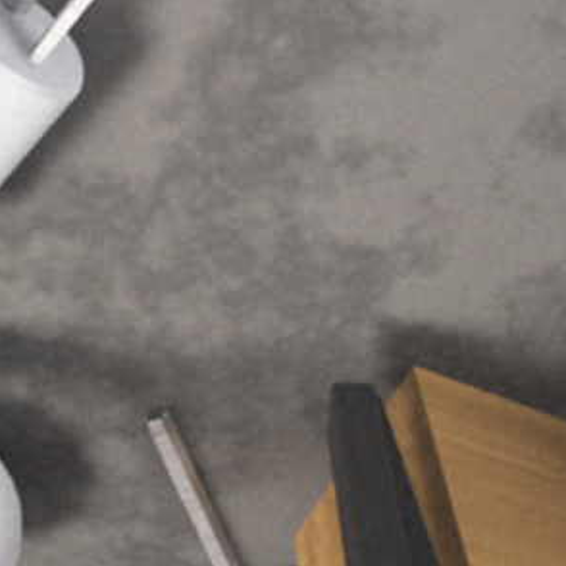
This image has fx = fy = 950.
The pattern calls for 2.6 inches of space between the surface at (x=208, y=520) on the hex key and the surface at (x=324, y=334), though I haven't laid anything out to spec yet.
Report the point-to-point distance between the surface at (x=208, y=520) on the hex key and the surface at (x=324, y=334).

2.1 inches

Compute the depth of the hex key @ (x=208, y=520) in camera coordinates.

8.3 inches

